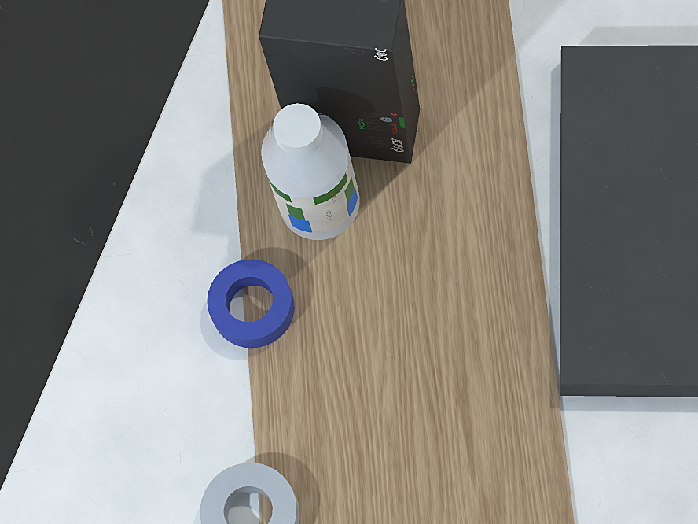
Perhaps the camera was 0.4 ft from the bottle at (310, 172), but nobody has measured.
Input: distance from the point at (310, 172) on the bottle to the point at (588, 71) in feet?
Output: About 0.7 ft.
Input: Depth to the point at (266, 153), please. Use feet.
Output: Looks like 4.2 ft.
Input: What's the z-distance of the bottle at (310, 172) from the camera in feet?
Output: Roughly 4.1 ft.
